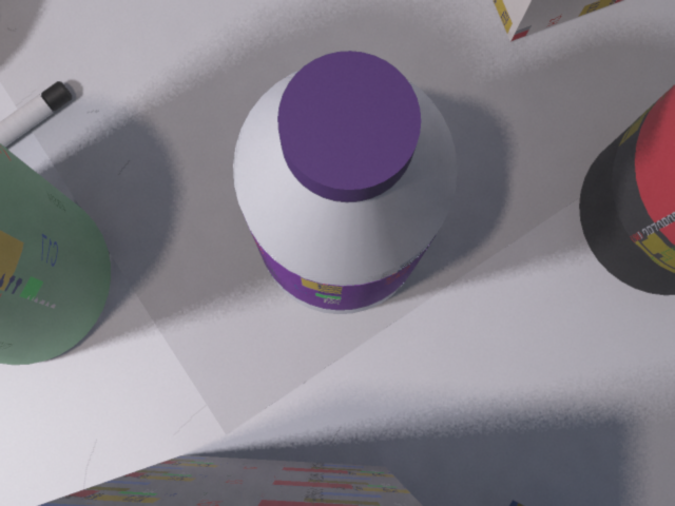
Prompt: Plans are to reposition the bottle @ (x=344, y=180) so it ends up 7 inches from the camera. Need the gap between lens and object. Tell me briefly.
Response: In camera coordinates, the bottle @ (x=344, y=180) has a depth of 8 inches.

